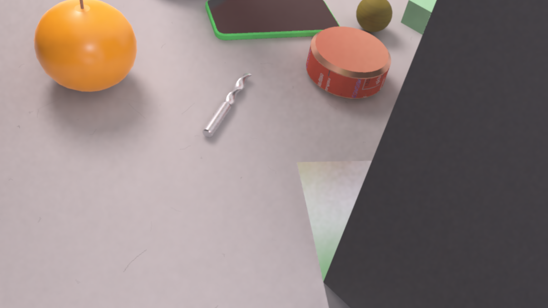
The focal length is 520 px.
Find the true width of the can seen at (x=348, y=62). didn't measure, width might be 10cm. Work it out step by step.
Distance ≈ 52.2 cm
Endpoints: (309, 49), (386, 75)
Size in the image = √((386 − 309)² + (75 − 49)²) = 81 px
Real size = distance × size in the image / focal length = 52.2 × 81 / 520 = 8.1 cm
